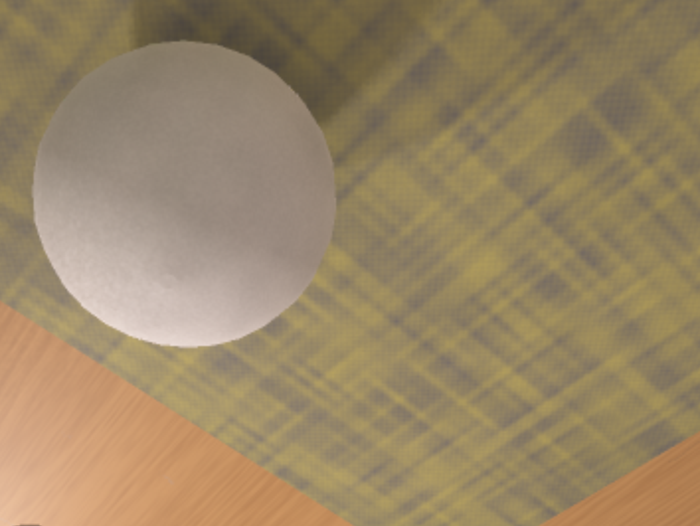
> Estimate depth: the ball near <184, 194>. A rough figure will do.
15 centimeters
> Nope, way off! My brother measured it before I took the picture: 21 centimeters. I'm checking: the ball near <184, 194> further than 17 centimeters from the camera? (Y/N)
Y
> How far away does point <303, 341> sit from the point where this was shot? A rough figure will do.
34 centimeters
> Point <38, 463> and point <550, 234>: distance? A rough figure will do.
25 centimeters
